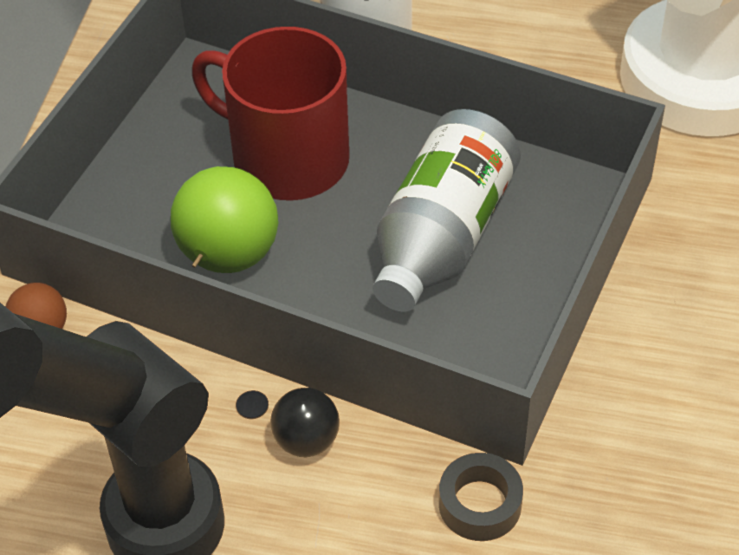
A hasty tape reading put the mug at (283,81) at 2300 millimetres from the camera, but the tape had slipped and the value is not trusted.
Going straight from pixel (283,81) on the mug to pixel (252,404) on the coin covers 255 millimetres.
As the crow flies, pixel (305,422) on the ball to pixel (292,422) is 8 millimetres.
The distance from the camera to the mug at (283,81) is 1110 millimetres.
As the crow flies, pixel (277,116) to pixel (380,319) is 151 millimetres.
